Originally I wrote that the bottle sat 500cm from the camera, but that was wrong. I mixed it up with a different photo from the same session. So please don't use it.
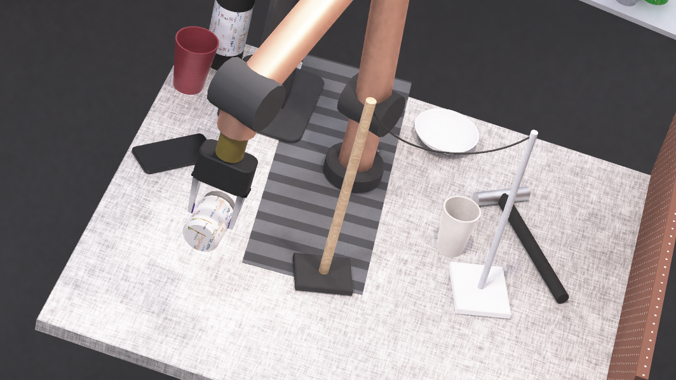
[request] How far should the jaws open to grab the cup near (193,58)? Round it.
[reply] 7cm
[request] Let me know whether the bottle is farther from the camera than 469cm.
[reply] No
